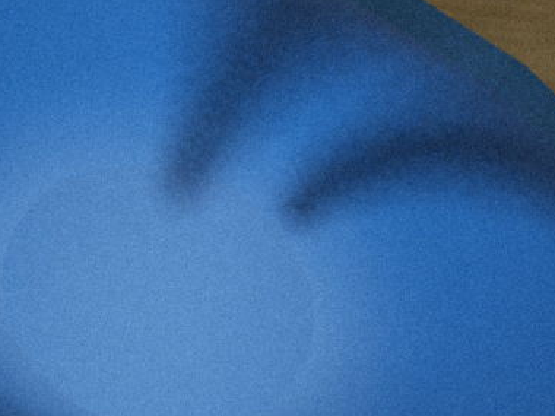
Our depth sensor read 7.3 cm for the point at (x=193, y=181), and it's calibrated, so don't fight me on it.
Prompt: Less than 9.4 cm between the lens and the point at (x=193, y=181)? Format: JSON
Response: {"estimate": true}

